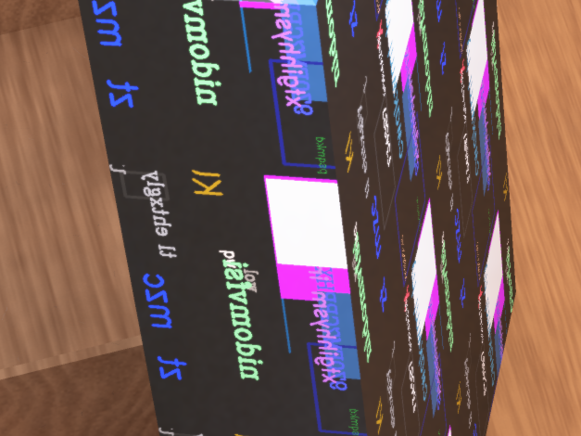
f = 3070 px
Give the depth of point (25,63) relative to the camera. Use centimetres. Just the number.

108.2

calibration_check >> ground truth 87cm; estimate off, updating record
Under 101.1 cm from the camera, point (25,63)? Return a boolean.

True

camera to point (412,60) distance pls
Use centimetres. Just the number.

61.8

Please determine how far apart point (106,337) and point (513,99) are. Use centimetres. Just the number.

13.7

